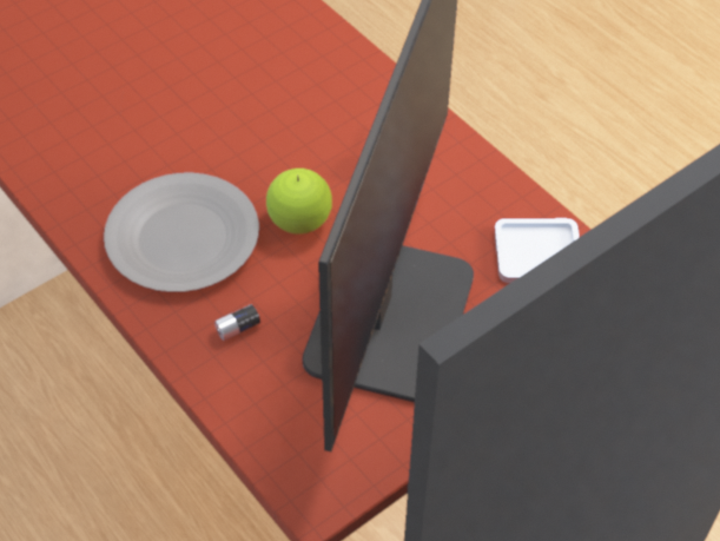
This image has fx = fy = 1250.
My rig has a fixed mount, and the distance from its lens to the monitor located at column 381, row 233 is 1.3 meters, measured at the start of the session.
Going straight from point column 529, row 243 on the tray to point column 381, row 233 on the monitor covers 0.4 meters.
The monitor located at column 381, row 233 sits 1.3 meters from the camera.
